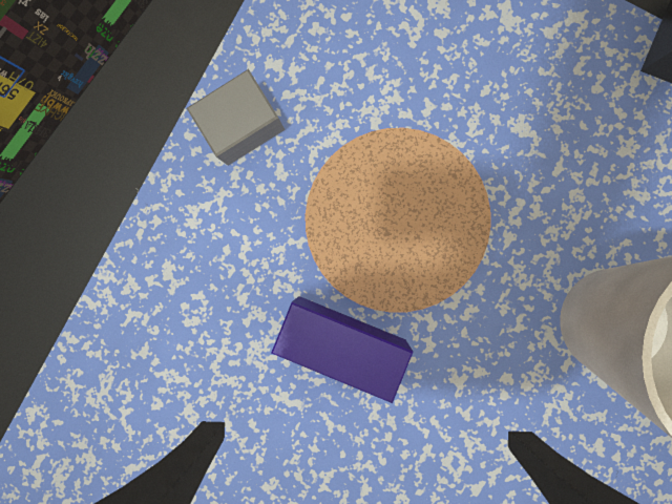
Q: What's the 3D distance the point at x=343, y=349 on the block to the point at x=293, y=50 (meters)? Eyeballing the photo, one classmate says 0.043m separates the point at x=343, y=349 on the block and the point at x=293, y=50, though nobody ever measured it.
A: 0.16
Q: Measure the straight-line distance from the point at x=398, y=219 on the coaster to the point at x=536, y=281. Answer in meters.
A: 0.08
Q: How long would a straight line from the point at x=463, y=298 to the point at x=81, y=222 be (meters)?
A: 0.214
